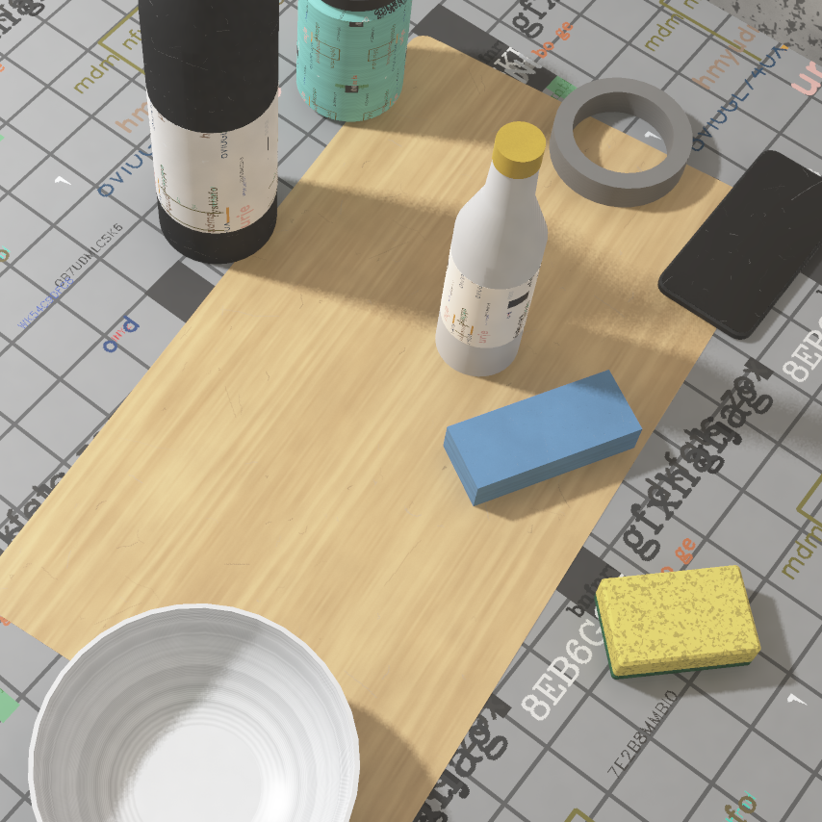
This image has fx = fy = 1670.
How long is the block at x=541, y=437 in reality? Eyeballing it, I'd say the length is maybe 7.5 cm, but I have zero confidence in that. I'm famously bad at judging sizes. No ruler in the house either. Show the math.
Depth ≈ 112.9 cm
Edges: (454, 468), (628, 405)
Apparent size = √((628 − 454)² + (468 − 405)²) = 185 px
Real size = depth × apparent size ÷ focal length = 112.9 × 185 ÷ 1670 = 12.5 cm
